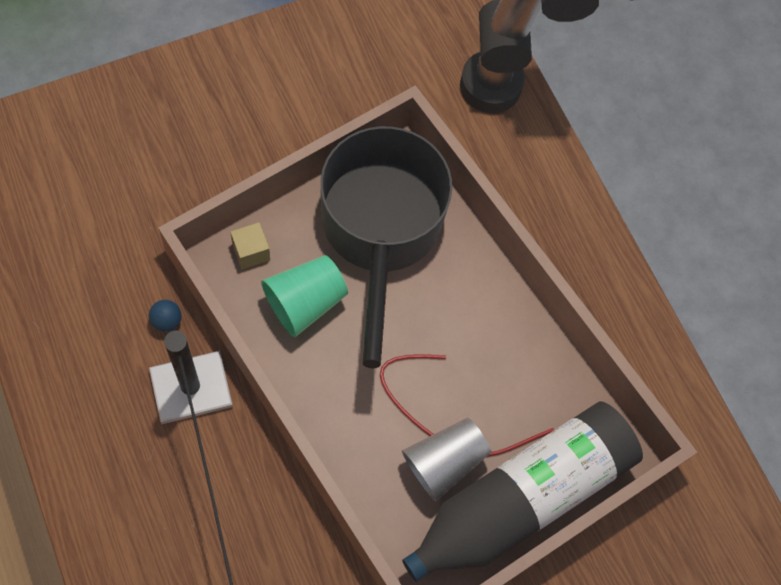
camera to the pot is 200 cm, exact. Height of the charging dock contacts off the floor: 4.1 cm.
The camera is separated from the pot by 200 cm.
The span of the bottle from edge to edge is 11 cm.
